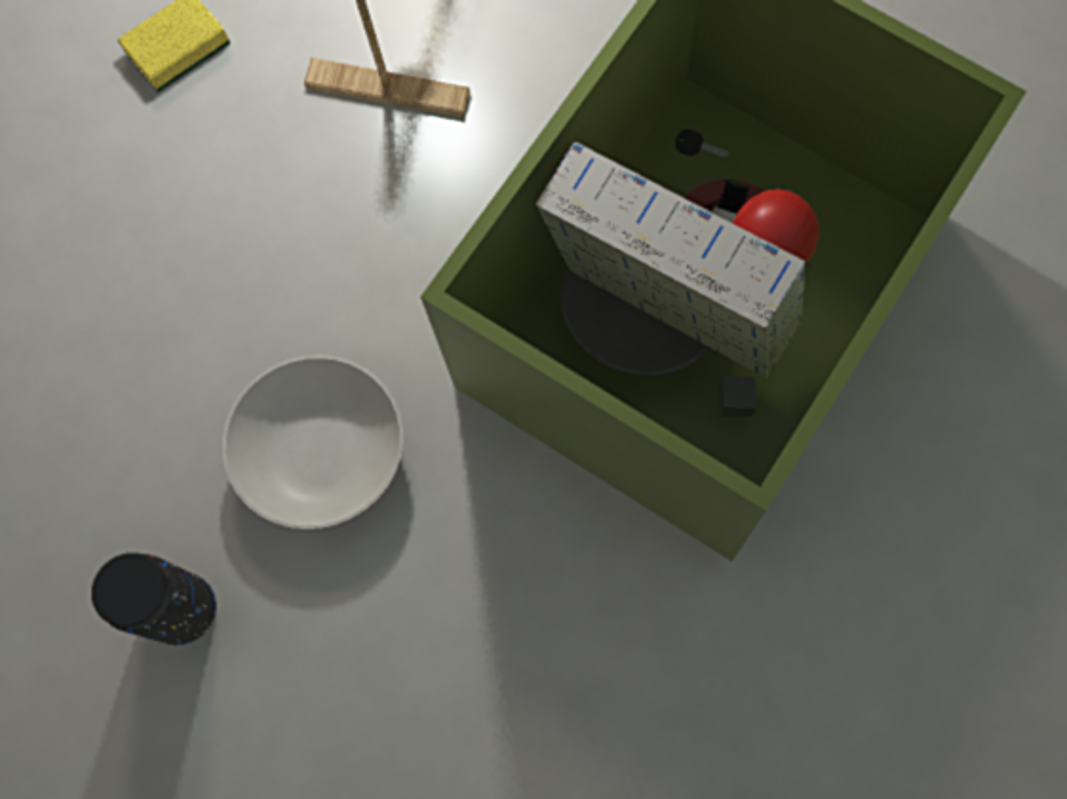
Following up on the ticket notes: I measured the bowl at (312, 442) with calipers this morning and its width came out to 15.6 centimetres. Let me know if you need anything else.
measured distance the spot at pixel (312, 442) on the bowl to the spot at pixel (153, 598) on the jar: 21.7 centimetres
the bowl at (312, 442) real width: 15.6 centimetres
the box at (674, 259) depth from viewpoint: 89.4 centimetres
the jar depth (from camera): 92 centimetres
